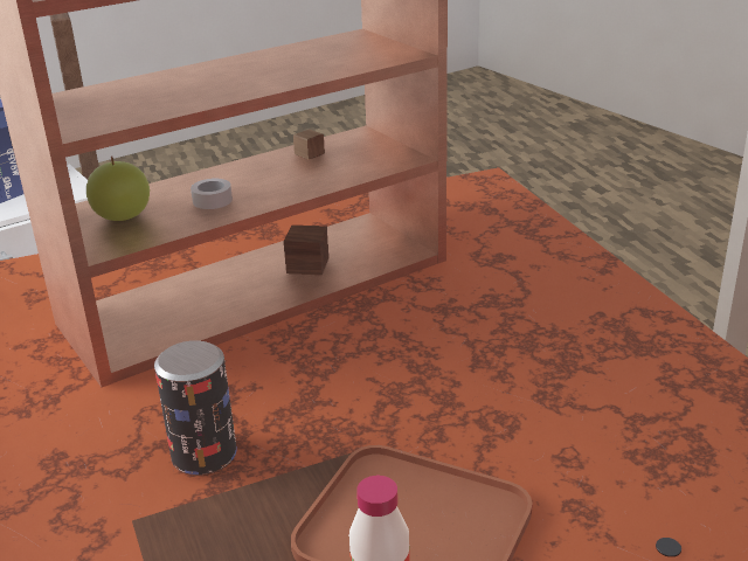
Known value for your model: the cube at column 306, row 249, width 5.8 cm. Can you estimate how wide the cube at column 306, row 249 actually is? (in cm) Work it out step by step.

Real size = 5.8 cm (your figure)
Answer: 5.8 cm
